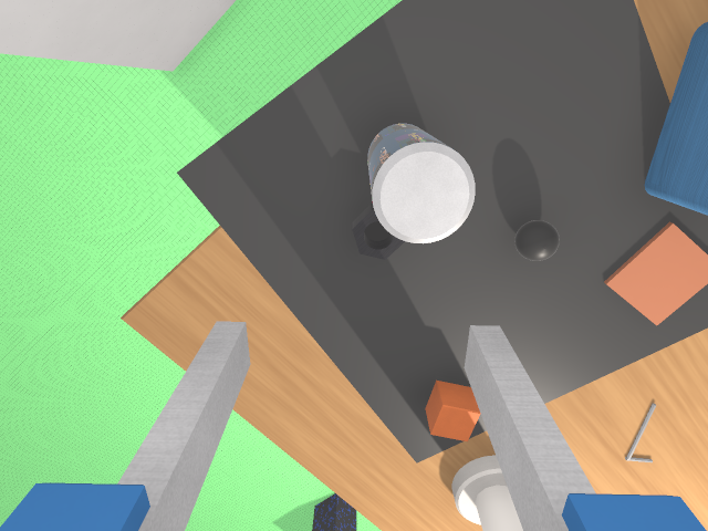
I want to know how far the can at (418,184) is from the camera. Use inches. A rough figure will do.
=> 8 in
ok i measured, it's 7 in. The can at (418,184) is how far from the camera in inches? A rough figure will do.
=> 7 in
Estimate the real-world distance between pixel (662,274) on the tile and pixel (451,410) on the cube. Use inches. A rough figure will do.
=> 7 in
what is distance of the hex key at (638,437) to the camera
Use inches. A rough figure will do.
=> 15 in
